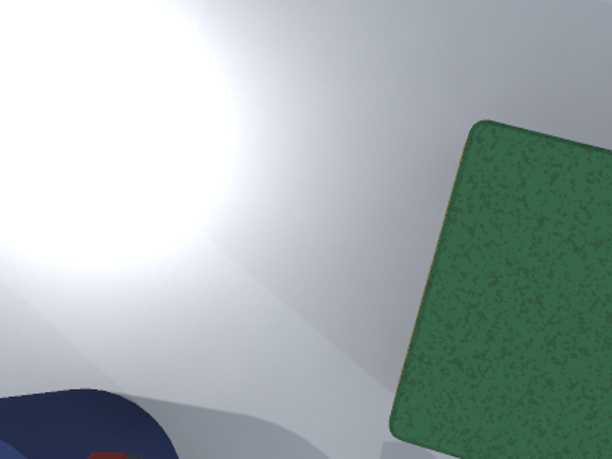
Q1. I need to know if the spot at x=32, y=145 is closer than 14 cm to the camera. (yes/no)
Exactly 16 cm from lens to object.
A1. no

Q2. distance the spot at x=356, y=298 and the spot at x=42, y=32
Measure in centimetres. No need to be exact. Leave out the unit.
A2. 7

